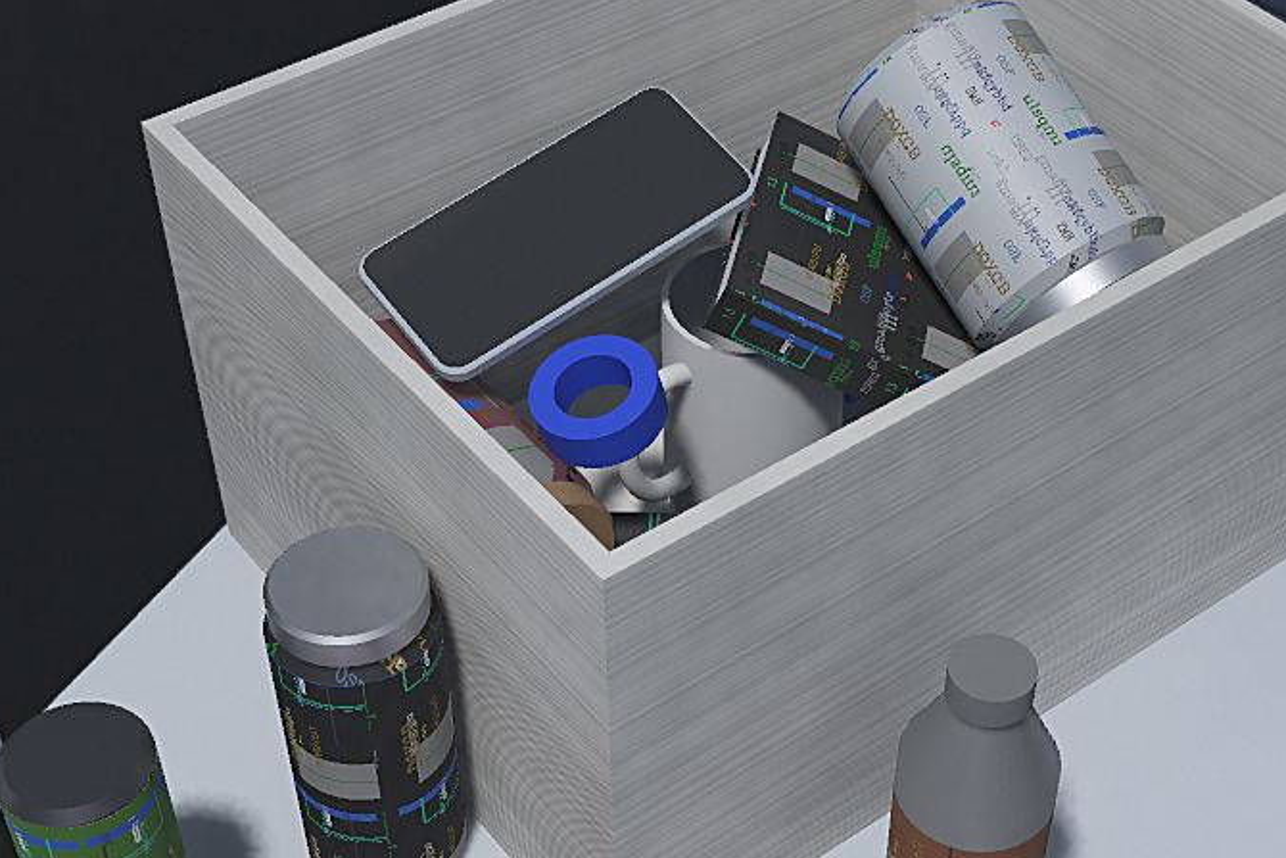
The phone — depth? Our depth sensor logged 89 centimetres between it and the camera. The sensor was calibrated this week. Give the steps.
Depth ~ 89.0 cm (as stated)
Answer: 89.0 cm
